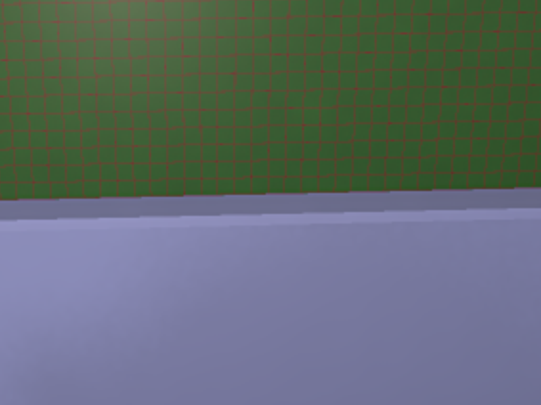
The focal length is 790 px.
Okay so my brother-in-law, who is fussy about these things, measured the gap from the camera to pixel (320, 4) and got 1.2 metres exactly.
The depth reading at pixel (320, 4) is 1.2 metres.
